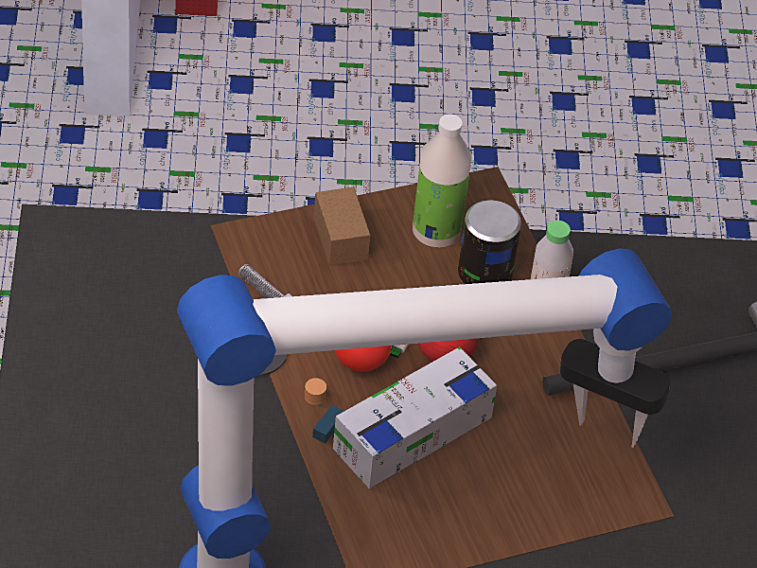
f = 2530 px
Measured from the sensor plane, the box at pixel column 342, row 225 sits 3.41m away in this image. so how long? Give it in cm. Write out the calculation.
Depth ~ 341.0 cm (your figure)
Endpoints: (330, 190), (353, 261)
Size in pixels = sqrt((353 - 330)**2 + (261 - 190)**2) = 75 px
Actual size = depth * size in pixels / focal length = 341.0 * 75 / 2530 = 10.1 cm
